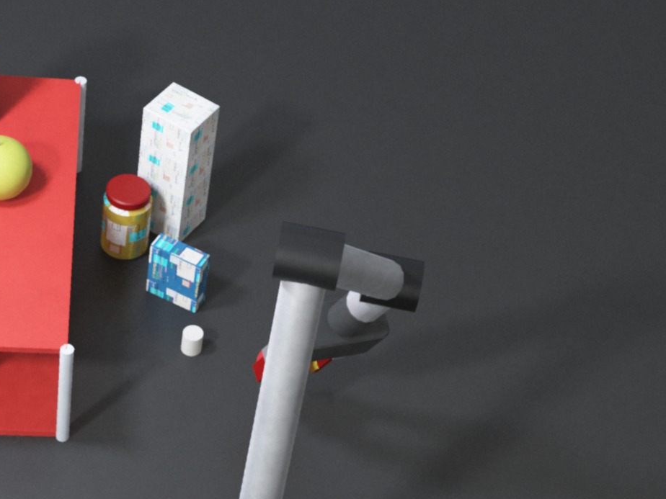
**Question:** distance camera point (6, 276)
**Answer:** About 2.02 m from the camera.

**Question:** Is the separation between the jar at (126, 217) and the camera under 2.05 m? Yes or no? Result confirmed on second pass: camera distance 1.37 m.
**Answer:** Yes.

